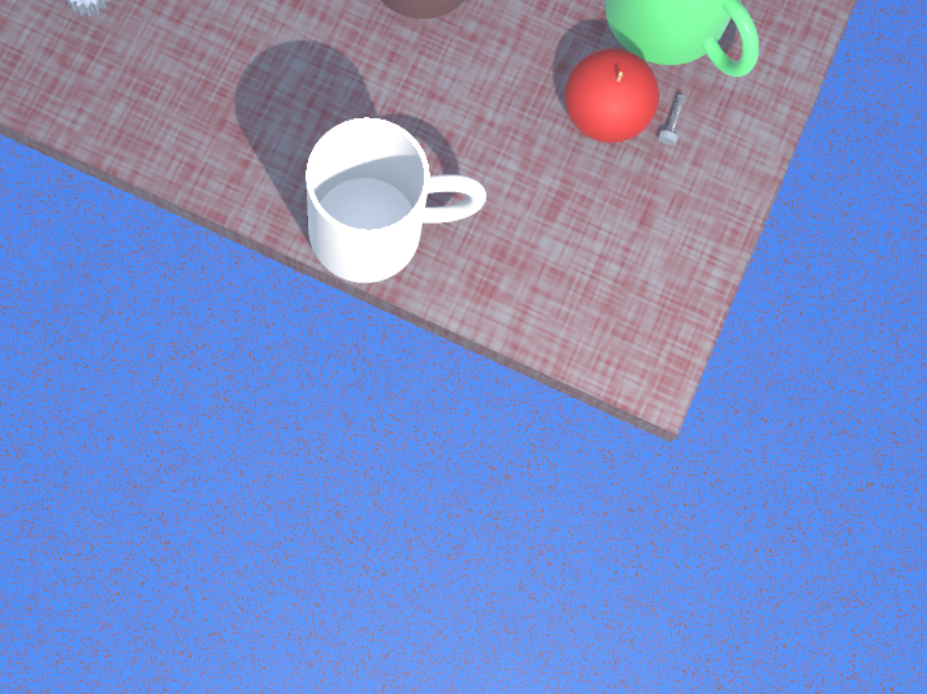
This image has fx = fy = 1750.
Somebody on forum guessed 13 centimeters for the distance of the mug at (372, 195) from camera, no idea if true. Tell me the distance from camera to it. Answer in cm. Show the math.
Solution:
True size ≈ 8.6 cm
Endpoints: (311, 241), (424, 154)
Size in pixels = √((424 − 311)² + (241 − 154)²) = 143 px
Depth = focal length × true size ÷ size in pixels = 1750 × 8.6 ÷ 143 = 105.2 cm
